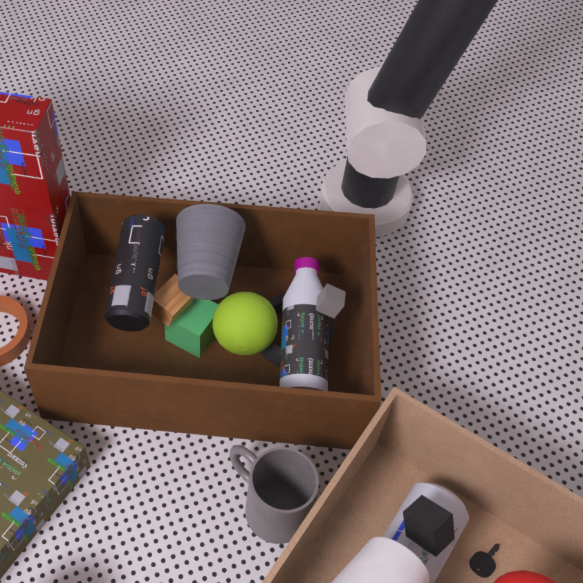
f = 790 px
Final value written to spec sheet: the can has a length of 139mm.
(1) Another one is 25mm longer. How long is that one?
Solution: 164mm
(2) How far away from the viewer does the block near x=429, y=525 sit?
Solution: 748mm
